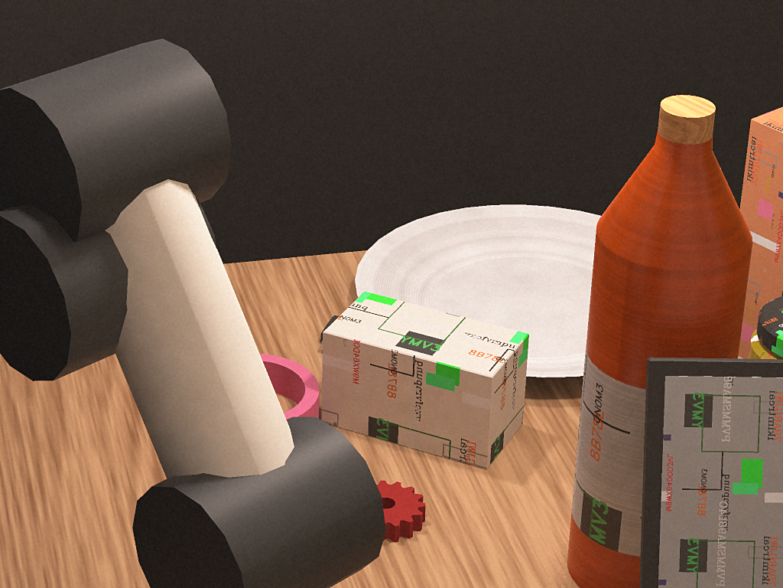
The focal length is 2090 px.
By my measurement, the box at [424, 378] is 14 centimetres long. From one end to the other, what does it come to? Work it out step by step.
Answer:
Actual size = 14.0 cm (your figure)
Answer: 14.0 cm
